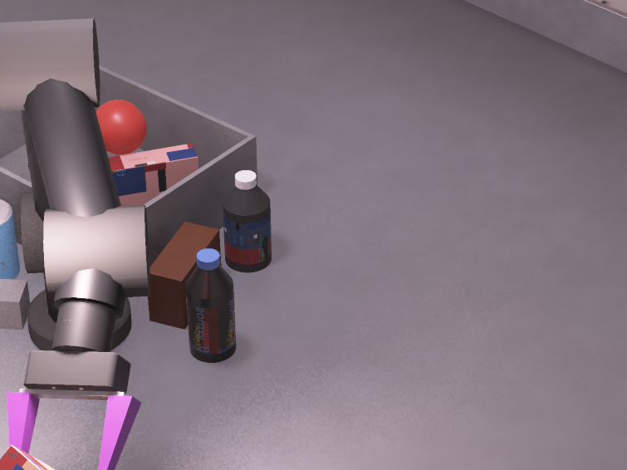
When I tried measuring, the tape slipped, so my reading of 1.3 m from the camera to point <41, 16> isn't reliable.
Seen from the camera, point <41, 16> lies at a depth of 3.1 m.
